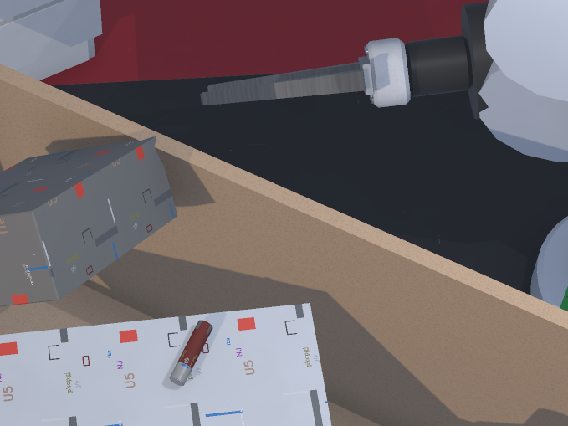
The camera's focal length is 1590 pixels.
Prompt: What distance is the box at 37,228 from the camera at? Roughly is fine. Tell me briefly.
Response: The depth of the box at 37,228 is 36 in.

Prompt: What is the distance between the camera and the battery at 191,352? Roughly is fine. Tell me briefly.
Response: Seen from the camera, the battery at 191,352 lies at a depth of 40 in.

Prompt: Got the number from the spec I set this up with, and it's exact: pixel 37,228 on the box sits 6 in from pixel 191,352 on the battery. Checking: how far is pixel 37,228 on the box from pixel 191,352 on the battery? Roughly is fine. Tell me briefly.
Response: Pixel 37,228 on the box and pixel 191,352 on the battery are 6 in apart.

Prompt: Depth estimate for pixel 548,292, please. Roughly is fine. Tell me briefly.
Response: The camera sees pixel 548,292 at a depth of 46 in.

